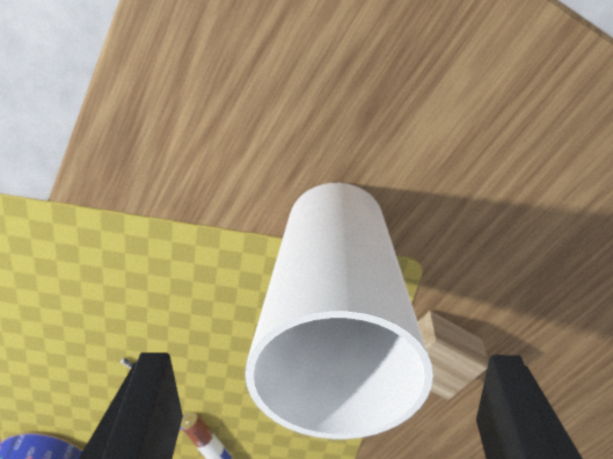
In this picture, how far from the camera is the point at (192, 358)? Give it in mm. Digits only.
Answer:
376
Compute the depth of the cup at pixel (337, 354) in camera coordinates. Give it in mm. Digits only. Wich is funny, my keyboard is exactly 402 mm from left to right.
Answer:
274
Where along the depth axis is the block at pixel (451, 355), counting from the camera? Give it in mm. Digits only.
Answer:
332
